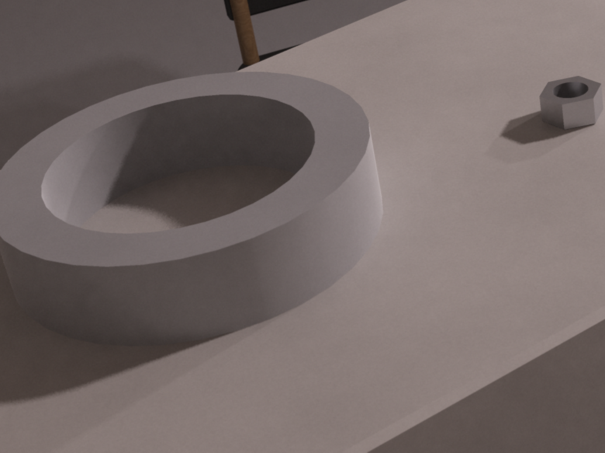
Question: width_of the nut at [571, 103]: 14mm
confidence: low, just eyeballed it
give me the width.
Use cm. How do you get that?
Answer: Depth ≈ 41.9 cm
Edge pixels: (541, 106), (602, 99)
Size in the image = √((602 − 541)² + (106 − 99)²) = 61 px
Focal length ≈ 1440 px
True size = depth × size in the image / focal length = 41.9 × 61 / 1440 = 1.8 cm
